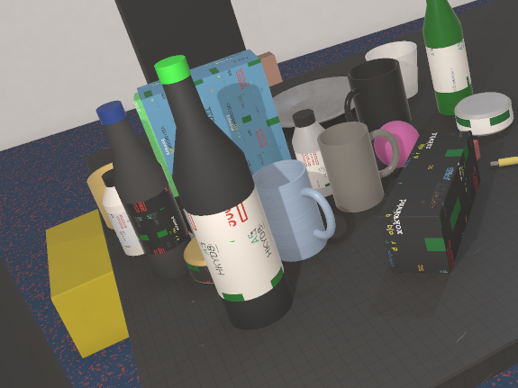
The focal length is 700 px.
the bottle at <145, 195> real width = 2.3 in
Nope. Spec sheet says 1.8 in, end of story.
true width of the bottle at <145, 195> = 1.8 in
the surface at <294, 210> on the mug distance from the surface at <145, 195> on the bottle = 5.5 in
